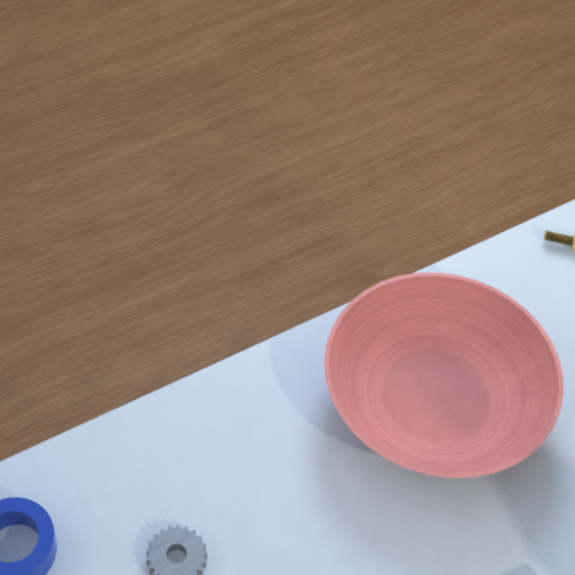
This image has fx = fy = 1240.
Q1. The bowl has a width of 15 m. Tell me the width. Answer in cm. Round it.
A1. It looks closer to 15cm, so I'd double-check that 15 m.

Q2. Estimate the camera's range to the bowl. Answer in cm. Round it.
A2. 82cm

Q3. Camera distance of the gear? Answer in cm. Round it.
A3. 74cm

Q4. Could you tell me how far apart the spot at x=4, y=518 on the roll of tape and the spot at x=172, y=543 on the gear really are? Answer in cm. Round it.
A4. 10cm

